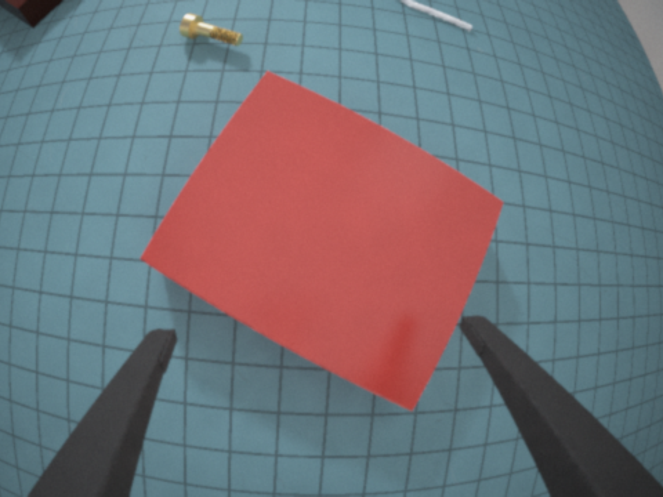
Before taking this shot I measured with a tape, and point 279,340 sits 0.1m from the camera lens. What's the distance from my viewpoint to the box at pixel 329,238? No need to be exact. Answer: 0.11m
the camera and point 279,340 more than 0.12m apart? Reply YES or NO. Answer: NO
